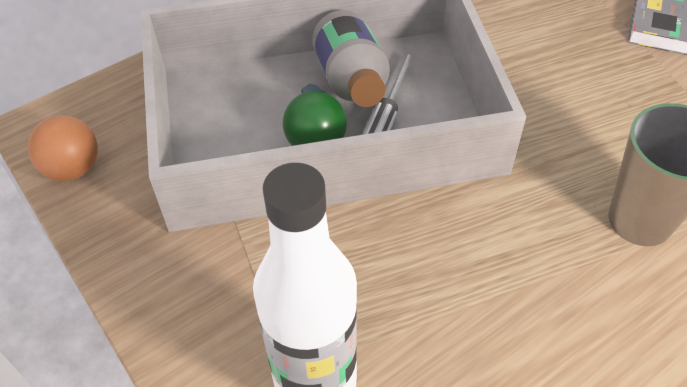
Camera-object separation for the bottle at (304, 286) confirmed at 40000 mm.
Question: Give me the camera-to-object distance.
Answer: That 40000 mm doesn't fit this picture. I'd estimate 390 mm.

